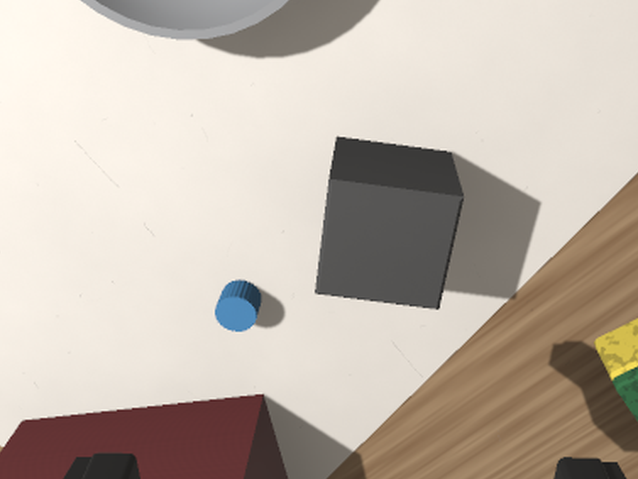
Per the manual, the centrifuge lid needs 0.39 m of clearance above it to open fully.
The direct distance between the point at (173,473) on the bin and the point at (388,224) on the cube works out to 0.145 m.
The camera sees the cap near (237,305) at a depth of 0.269 m.
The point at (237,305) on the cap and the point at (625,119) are 0.167 m apart.
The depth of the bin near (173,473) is 0.275 m.
